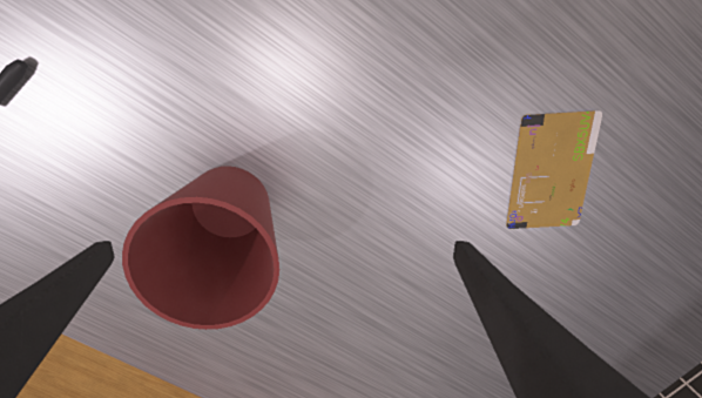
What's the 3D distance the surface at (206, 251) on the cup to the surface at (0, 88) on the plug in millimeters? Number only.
159
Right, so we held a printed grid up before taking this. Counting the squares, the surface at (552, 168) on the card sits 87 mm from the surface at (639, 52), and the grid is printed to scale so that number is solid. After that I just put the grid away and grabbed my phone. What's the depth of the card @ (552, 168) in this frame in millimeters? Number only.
279
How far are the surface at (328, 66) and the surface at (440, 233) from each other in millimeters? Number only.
148
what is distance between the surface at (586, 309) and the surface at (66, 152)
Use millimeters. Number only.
413
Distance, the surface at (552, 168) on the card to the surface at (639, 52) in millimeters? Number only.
87
